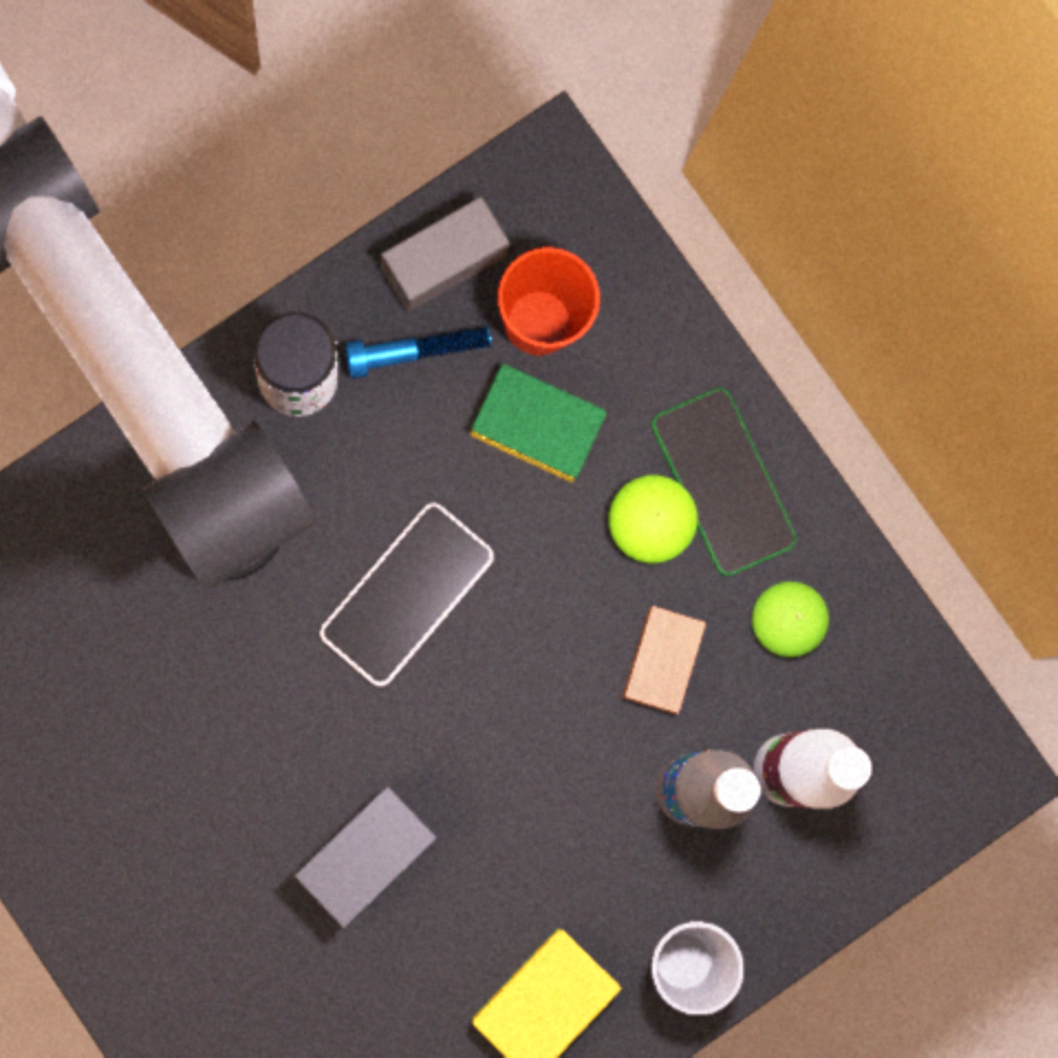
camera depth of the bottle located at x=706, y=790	175 cm
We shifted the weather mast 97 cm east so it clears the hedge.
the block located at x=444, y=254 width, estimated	5 cm
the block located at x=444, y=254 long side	10 cm
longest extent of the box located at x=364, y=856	10 cm
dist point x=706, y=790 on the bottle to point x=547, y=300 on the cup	46 cm
